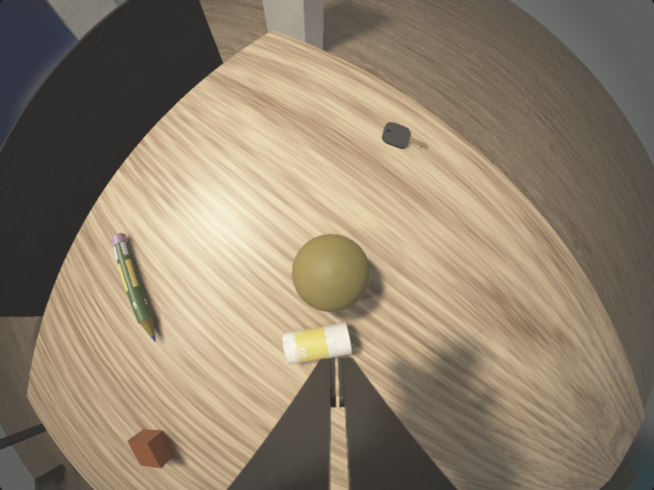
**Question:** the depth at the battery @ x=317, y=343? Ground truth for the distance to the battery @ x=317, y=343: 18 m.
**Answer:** It looks closer to 18 centimetres, so I'd double-check that 18 m.

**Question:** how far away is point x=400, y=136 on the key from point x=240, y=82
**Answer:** 19 centimetres.

